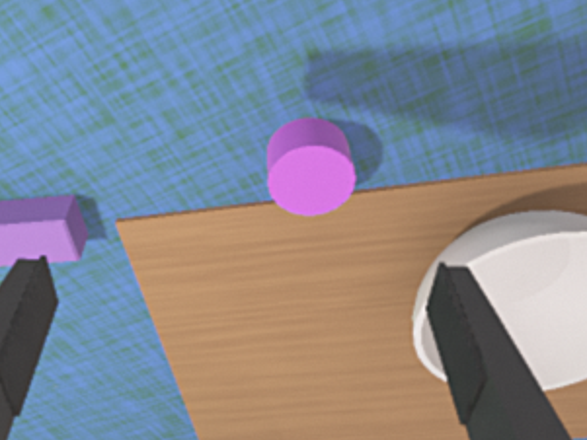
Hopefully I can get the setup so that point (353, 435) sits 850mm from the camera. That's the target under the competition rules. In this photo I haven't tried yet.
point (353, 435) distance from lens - 395mm
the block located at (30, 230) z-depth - 241mm
